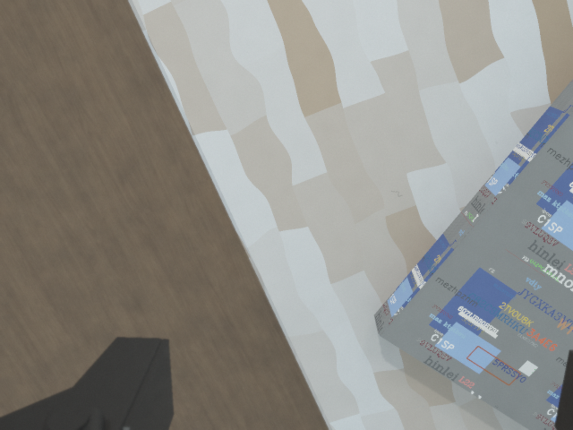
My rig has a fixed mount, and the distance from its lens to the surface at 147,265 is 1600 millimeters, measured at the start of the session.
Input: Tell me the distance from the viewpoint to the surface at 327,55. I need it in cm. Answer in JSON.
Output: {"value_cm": 29.9}
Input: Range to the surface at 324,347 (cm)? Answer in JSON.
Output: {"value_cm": 35.9}
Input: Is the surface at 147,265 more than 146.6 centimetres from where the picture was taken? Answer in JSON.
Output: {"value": true}
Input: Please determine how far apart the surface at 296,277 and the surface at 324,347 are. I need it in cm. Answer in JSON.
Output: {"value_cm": 5.2}
